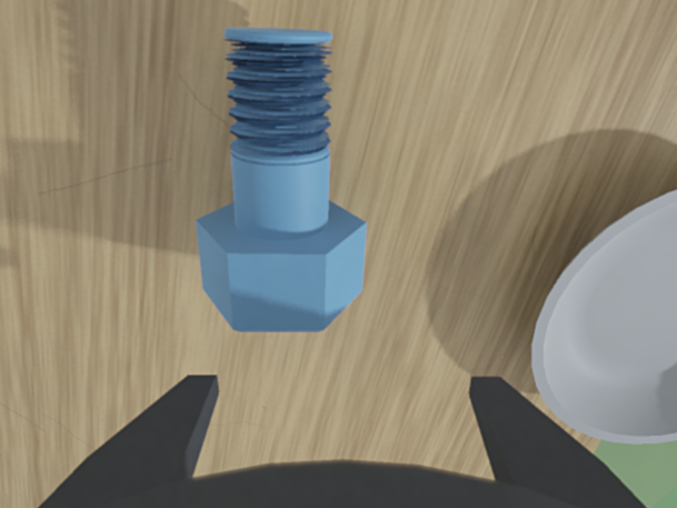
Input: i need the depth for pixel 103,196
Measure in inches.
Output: 4.5
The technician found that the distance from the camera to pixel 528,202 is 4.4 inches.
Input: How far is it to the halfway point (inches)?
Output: 2.2
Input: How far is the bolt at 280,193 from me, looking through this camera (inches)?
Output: 3.3
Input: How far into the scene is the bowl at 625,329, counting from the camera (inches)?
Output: 4.9
